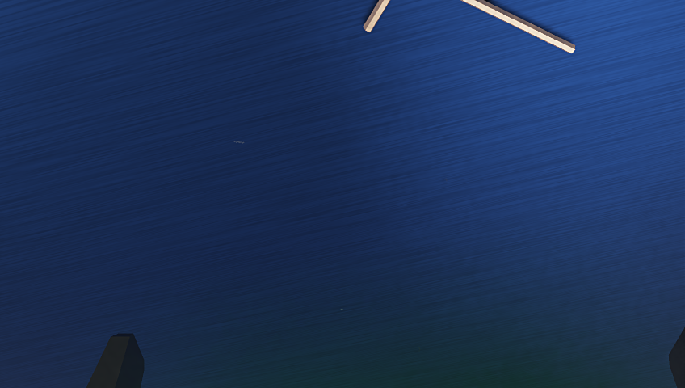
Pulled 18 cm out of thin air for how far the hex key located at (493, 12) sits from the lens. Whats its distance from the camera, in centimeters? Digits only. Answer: 21.1
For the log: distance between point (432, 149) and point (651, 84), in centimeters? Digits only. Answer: 7.9
